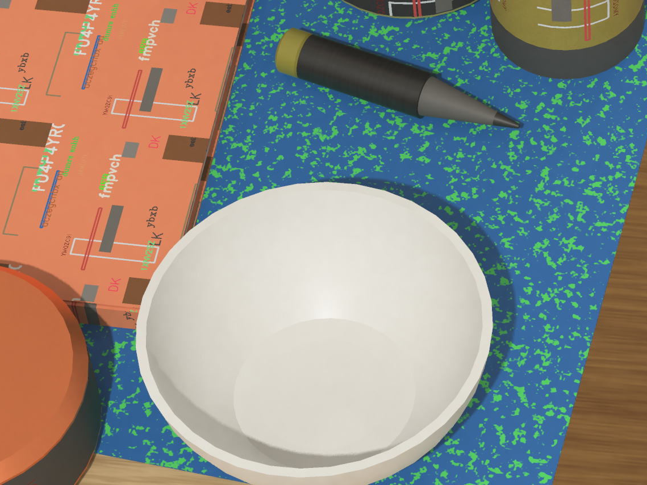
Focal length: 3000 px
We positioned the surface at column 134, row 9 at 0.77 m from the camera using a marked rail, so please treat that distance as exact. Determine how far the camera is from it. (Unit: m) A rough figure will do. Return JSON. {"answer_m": 0.77}
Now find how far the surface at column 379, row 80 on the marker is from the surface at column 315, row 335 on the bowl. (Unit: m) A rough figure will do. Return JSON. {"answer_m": 0.07}
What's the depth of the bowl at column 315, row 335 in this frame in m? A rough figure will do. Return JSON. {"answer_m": 0.71}
